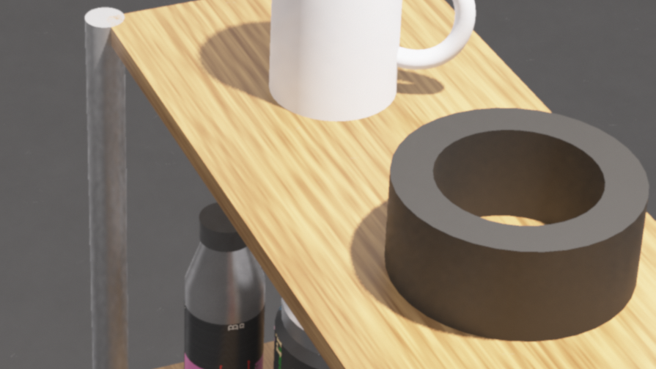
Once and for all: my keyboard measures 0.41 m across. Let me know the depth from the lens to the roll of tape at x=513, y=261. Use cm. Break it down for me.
Real size: about 11.1 cm
Edges: (387, 210), (642, 238)
Size in pixels = sqrt((642 - 387)^2 + (238 - 210)^2) = 257 px
Focal length: about 2250 px
Depth = focal length * real size / size in pixels = 2250 * 11.1 / 257 = 97.2 cm
